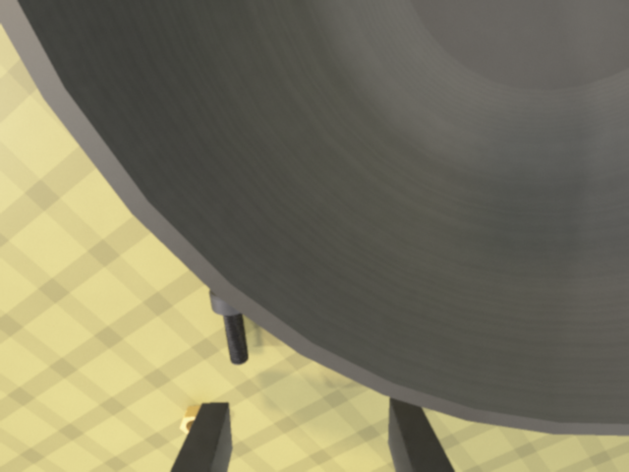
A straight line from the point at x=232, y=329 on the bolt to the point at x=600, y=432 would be 9 cm long.
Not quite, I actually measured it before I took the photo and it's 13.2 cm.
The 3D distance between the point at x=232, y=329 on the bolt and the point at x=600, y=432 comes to 13.2 cm.
